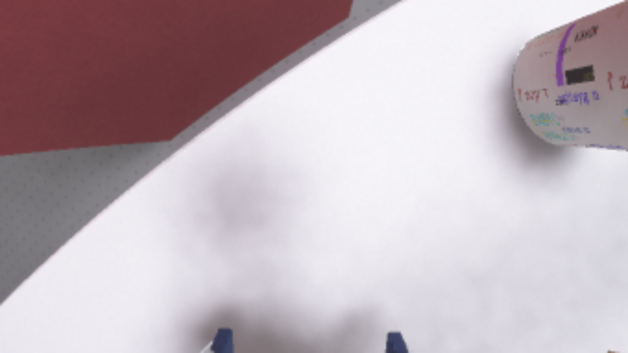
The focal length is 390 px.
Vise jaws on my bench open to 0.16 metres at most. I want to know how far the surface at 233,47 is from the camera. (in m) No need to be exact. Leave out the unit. 0.74
